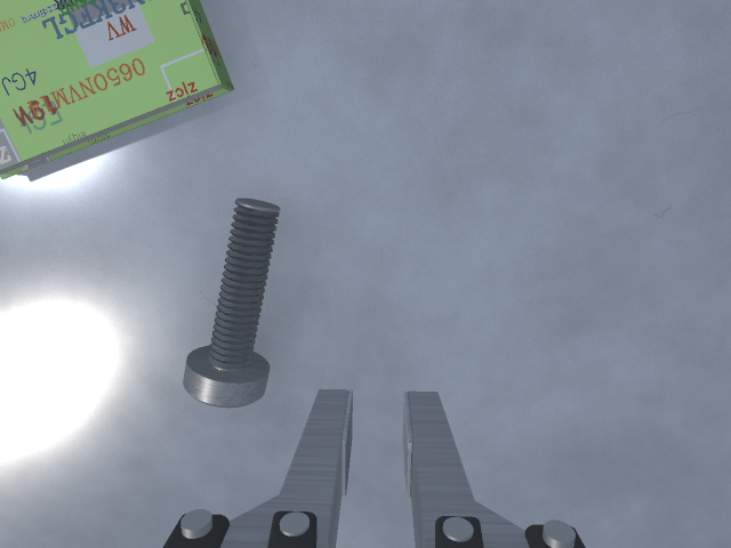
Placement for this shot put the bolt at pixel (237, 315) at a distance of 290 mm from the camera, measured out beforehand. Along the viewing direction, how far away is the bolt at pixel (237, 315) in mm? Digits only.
290
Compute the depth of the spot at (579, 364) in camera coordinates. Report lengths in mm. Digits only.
331
